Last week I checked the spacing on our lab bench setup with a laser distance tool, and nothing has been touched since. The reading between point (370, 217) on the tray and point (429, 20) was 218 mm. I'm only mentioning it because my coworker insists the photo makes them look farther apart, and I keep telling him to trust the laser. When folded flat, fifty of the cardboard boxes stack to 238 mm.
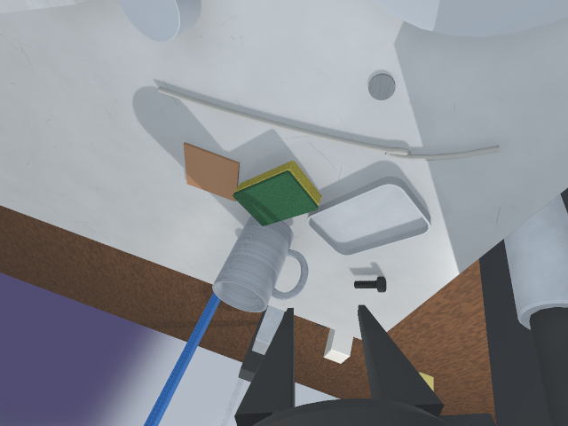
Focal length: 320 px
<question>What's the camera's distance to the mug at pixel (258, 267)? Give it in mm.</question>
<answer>391 mm</answer>
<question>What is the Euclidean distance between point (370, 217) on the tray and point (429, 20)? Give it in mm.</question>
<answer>218 mm</answer>
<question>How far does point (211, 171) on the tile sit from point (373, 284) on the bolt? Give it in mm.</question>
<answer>275 mm</answer>
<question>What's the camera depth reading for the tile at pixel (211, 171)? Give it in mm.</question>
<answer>411 mm</answer>
